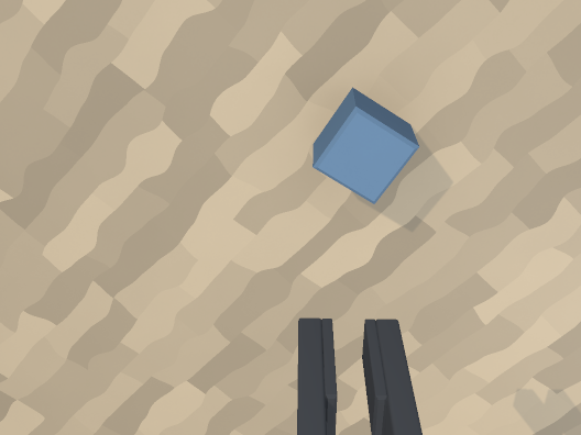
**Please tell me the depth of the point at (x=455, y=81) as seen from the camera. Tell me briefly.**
Looks like 23.1 cm.

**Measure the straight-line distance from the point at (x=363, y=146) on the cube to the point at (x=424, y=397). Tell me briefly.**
Estimated: 14.3 cm.

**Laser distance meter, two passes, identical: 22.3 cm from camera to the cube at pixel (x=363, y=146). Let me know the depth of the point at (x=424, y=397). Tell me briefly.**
31 cm.

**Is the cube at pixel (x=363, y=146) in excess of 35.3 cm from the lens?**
no

